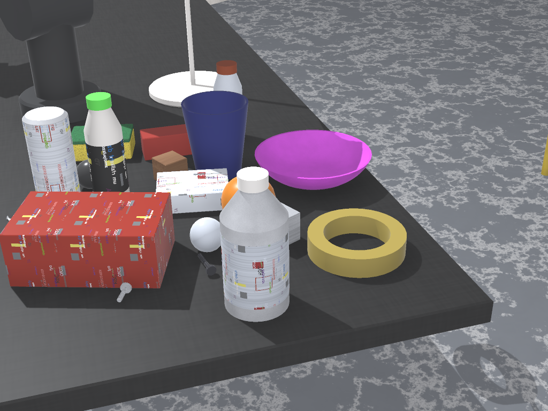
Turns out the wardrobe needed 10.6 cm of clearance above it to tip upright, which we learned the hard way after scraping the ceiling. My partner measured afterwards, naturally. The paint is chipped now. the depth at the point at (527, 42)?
389.5 cm

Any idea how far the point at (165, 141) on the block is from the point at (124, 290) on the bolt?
34.2 cm

